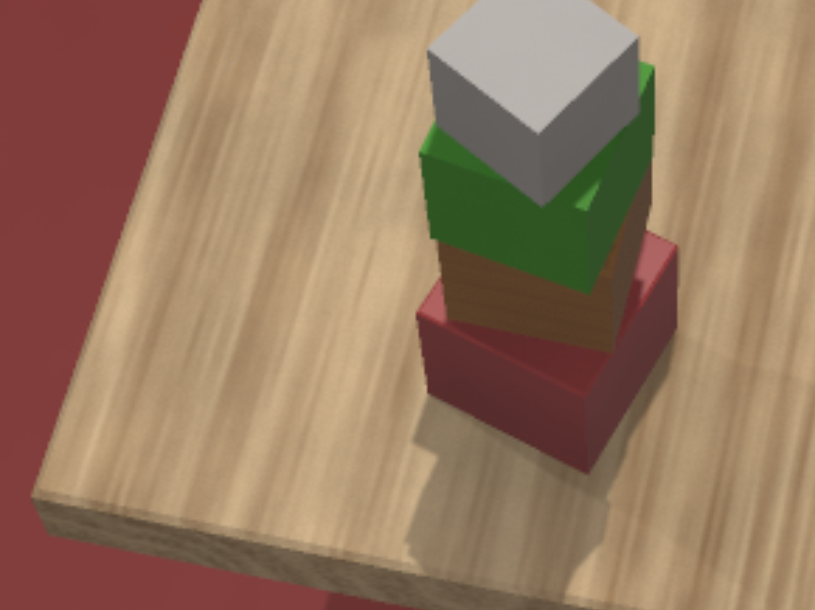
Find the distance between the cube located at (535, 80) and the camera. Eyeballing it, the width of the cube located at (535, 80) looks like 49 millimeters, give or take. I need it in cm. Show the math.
Physical size ~ 4.5 cm
Opposite edges: (466, 147), (602, 11)
Apparent size = sqrt((602 - 466)**2 + (147 - 11)**2) = 192 px
Focal length ~ 2820 px
Distance from the camera = focal length * physical size / apparent size = 2820 * 4.5 / 192 = 66.1 cm
